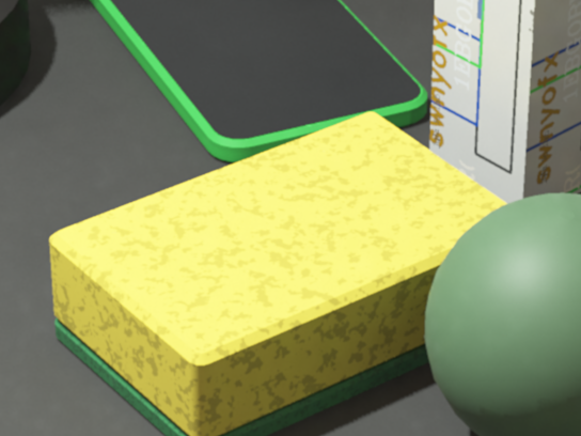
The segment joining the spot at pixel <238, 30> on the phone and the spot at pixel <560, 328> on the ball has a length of 24 cm.
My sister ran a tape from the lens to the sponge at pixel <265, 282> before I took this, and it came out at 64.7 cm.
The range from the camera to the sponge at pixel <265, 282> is 64.7 cm.
